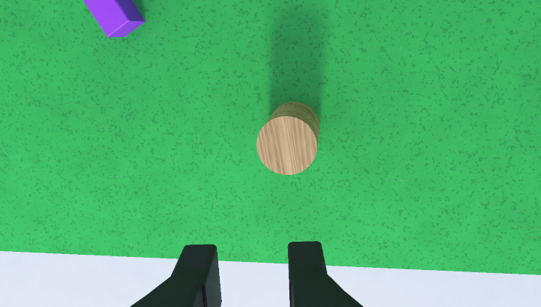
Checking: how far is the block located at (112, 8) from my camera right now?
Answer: 0.29 m.
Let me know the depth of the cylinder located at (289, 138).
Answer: 0.266 m.
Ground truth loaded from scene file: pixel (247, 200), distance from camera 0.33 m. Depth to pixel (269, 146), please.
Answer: 0.255 m.
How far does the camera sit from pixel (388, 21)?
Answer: 0.275 m.
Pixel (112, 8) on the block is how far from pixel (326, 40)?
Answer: 0.15 m.
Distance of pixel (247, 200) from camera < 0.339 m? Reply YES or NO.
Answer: YES.
